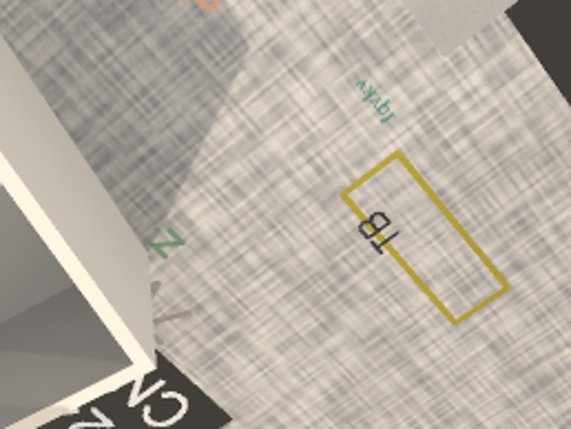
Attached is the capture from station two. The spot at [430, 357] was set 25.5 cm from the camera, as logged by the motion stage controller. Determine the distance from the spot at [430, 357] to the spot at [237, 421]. 5.9 cm
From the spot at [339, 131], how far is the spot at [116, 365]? 8.2 cm
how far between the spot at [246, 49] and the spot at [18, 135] 6.2 cm
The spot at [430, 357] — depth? 25.5 cm
